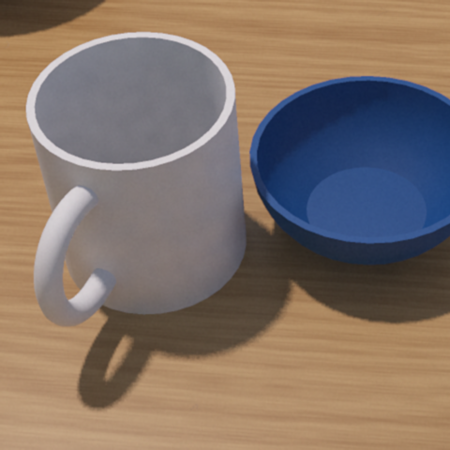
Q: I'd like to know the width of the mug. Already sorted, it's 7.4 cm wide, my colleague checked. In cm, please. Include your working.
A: Real size = 7.4 cm, as given
So the width is 7.4 cm.
